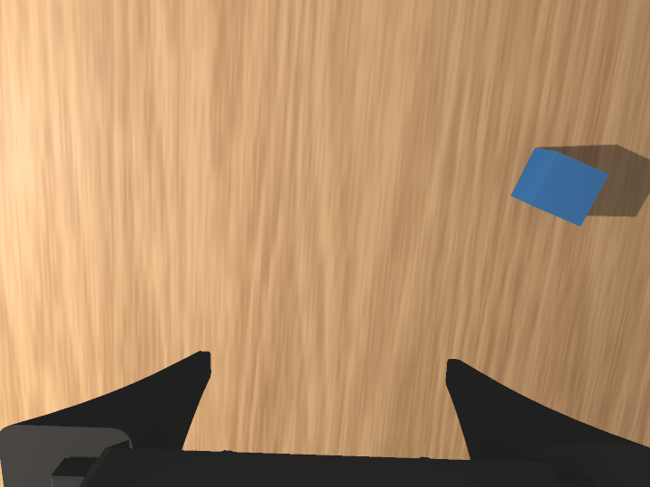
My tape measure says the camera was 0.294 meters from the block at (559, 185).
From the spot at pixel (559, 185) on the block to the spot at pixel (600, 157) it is 0.05 meters.
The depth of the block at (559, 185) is 0.294 meters.
